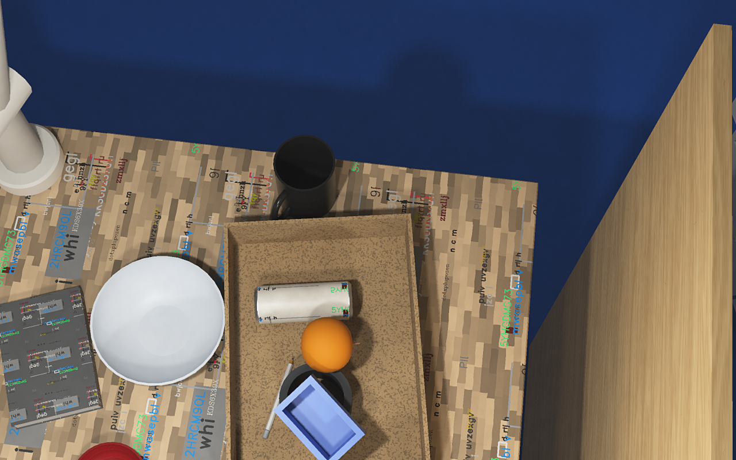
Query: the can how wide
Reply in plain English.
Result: The physical width of the can comes out to 0.05 meters.
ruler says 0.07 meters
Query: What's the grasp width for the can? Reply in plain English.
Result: The physical width of the can comes out to 0.07 meters.
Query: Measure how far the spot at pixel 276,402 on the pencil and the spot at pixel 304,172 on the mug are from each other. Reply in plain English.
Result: Between the spot at pixel 276,402 on the pencil and the spot at pixel 304,172 on the mug, the distance is 0.47 meters.
